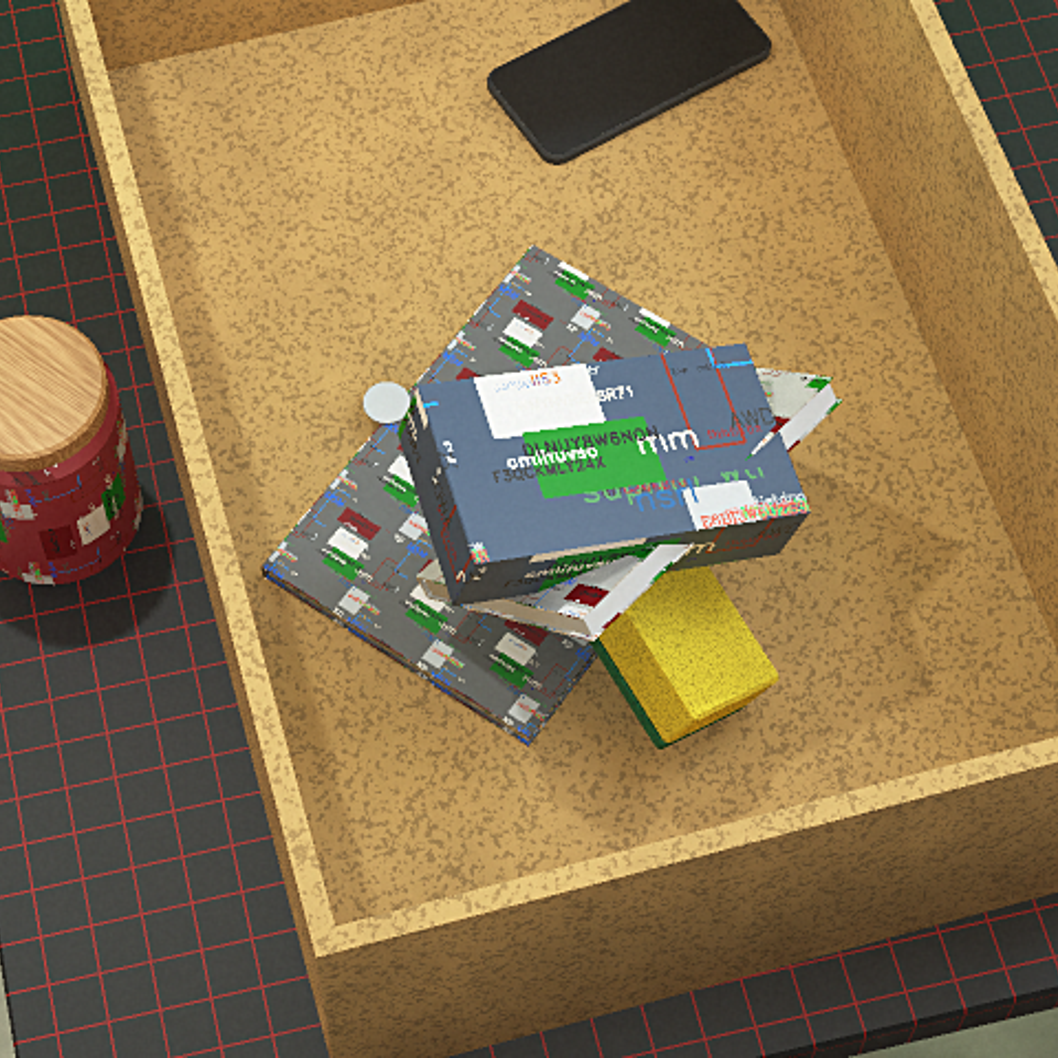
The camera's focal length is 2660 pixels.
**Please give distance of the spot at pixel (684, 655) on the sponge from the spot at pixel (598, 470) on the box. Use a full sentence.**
The Euclidean distance from the spot at pixel (684, 655) on the sponge to the spot at pixel (598, 470) on the box measures 10.5 cm.

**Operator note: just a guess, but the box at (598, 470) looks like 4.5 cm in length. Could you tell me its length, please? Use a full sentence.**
The true length of the box at (598, 470), not its pixel size, is 16.9 cm.

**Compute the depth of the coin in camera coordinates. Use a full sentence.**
The distance between the lens and the coin is 134.7 cm.

